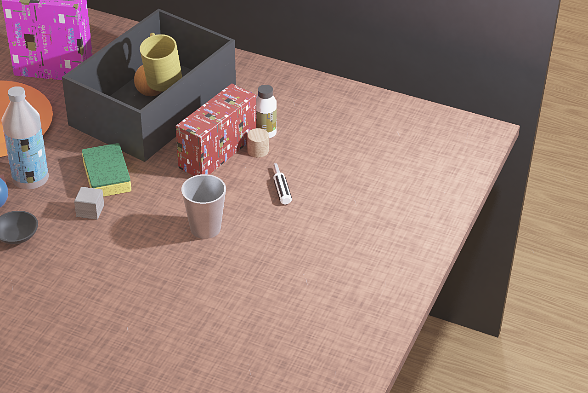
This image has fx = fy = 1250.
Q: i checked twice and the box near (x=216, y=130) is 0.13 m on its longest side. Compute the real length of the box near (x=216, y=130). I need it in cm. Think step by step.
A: True size = 13.0 cm, as given
So the length is 13.0 cm.
